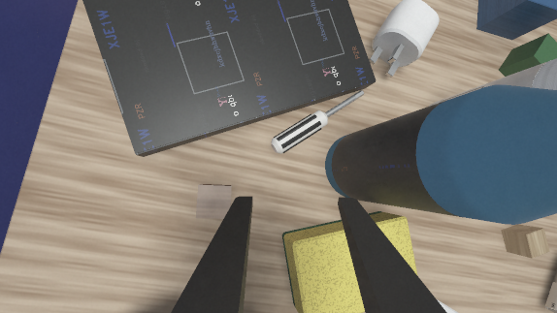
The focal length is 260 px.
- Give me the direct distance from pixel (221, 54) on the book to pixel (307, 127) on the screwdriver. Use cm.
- Approx. 9.4 centimeters
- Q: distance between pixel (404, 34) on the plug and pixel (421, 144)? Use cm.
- Approx. 14.6 centimeters
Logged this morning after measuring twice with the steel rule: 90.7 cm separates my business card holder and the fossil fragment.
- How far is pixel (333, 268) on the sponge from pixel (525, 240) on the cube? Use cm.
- Approx. 21.3 centimeters
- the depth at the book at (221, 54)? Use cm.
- Approx. 21.1 centimeters
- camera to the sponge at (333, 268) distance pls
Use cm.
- Approx. 19.8 centimeters
